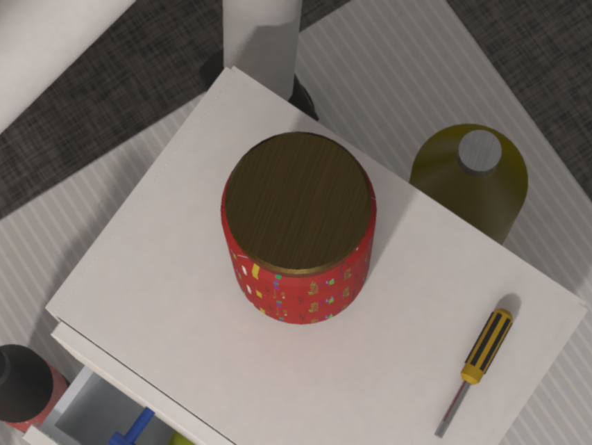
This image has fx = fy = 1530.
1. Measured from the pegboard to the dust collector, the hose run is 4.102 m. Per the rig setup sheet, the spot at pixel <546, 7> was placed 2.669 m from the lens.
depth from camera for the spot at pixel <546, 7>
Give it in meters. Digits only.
2.669
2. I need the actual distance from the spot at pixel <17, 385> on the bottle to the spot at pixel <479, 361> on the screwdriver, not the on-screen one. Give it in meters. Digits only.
0.488
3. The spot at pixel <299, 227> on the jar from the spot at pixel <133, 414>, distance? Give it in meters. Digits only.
0.522
